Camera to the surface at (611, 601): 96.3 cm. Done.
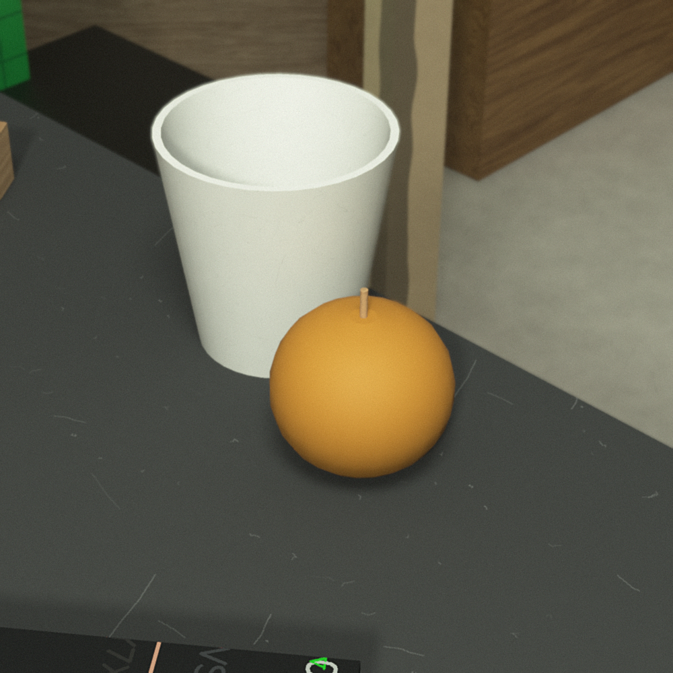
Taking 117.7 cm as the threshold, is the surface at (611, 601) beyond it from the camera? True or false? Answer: False
